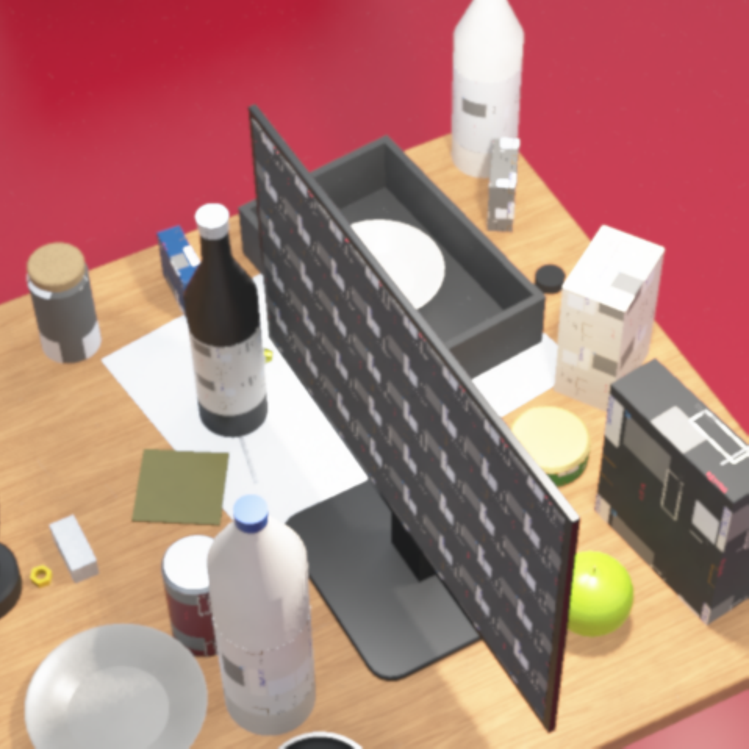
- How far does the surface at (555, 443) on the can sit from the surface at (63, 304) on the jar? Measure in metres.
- Looks like 0.53 m.
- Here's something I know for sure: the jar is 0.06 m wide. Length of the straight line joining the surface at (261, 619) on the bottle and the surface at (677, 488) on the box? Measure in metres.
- I get 0.4 m.
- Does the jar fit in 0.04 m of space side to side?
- nope
